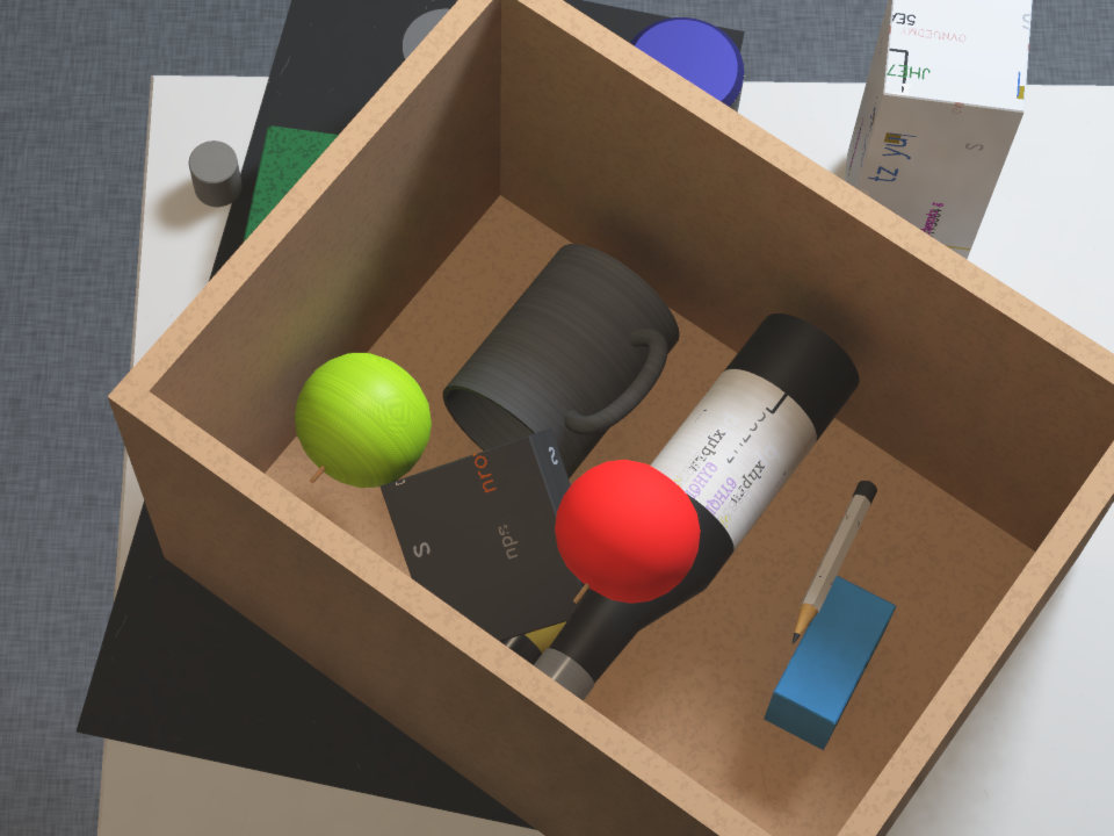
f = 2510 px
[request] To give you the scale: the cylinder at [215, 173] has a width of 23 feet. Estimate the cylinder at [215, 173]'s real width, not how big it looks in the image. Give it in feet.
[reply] About 0.1 feet, going by the photo. Is 23 feet a typo?
